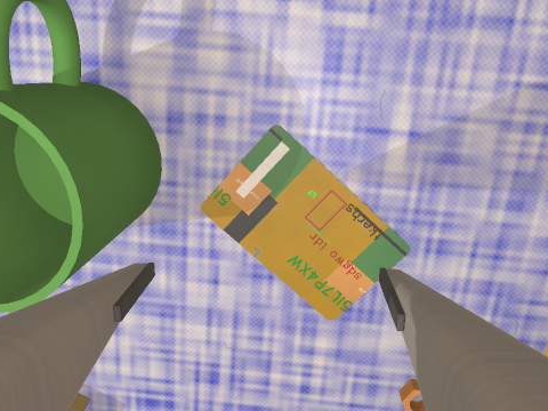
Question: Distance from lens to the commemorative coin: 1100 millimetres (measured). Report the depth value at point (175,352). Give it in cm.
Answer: 23.3cm.

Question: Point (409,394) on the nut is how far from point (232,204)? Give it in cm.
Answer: 12.8cm.

